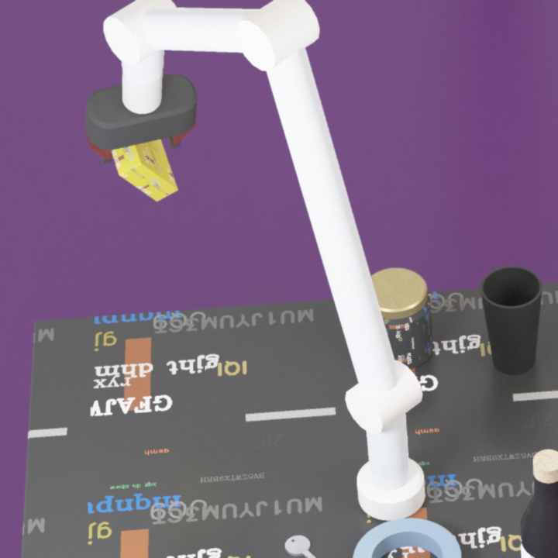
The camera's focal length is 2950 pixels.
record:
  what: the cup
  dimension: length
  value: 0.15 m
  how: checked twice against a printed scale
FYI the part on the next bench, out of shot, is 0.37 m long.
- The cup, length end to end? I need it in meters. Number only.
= 0.15
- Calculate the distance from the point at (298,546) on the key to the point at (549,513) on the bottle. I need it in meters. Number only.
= 0.41
